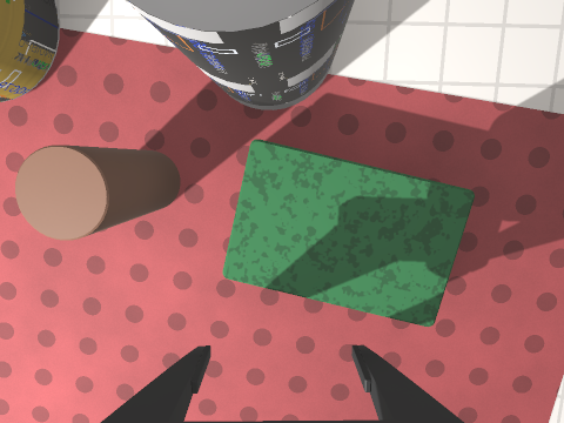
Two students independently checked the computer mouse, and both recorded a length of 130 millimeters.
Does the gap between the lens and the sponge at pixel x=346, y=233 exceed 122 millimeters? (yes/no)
Yes.

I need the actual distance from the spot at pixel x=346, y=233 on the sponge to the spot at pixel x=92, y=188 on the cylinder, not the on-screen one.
96 millimeters.

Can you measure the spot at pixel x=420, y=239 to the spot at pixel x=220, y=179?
99 millimeters.

